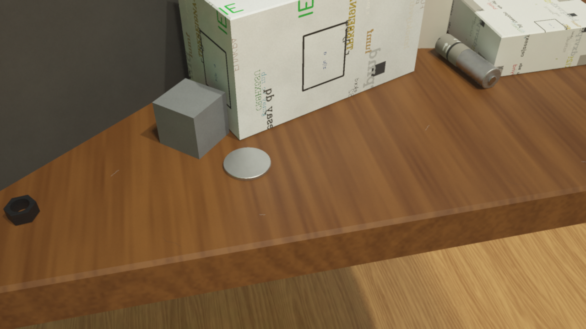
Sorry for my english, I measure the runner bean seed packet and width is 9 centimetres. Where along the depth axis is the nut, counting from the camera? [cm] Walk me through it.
True span ≈ 1.6 cm
Edge pixels: (10, 199), (33, 220)
Span in the image = √((33 - 10)² + (220 - 199)²) = 31 px
Focal length ≈ 570 px
Distance = focal length × true span / span in the image = 570 × 1.6 / 31 = 29.4 cm
